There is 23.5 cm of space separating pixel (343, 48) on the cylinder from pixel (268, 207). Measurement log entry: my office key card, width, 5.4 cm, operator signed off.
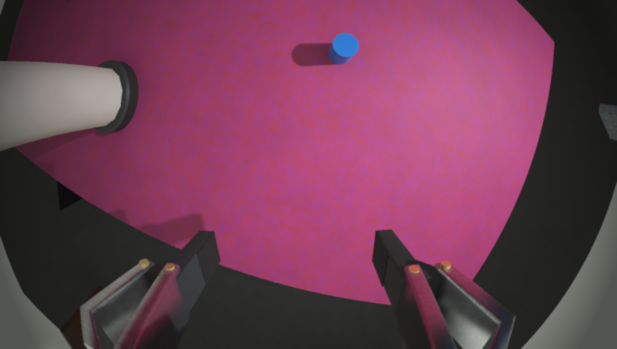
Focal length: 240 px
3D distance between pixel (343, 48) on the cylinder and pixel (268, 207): 23.5 cm.
